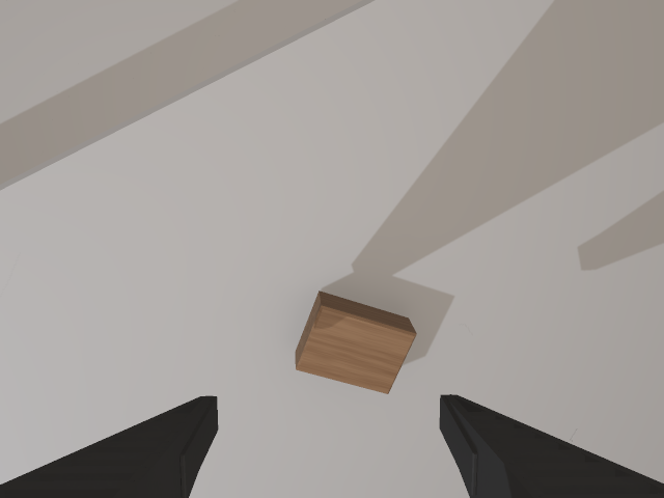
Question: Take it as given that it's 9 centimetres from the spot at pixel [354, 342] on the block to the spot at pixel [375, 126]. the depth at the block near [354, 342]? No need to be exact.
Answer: 19 centimetres

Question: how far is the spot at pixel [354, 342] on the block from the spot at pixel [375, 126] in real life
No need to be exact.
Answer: 9 centimetres

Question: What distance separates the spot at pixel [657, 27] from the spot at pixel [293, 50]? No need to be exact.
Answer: 14 centimetres

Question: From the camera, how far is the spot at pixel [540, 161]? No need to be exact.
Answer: 19 centimetres

